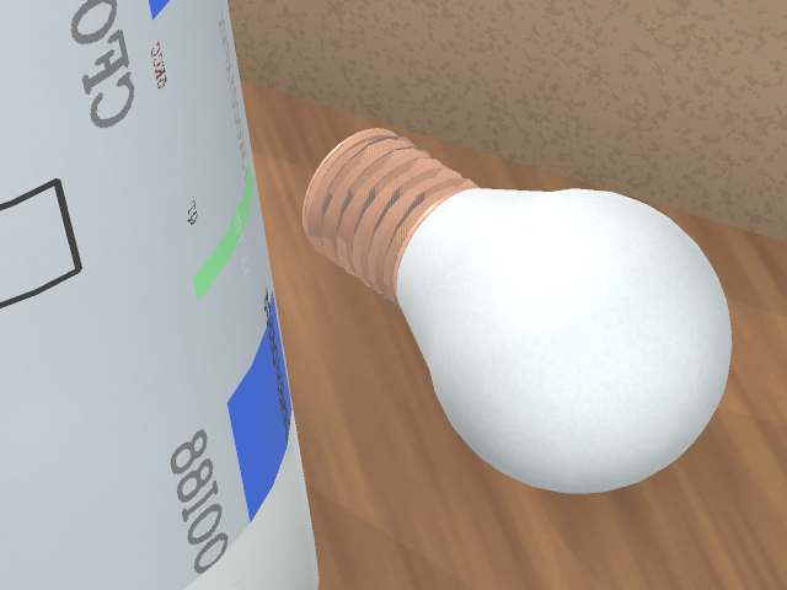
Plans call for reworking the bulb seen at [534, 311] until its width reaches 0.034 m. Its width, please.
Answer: about 0.043 m
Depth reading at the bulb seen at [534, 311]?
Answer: about 0.307 m
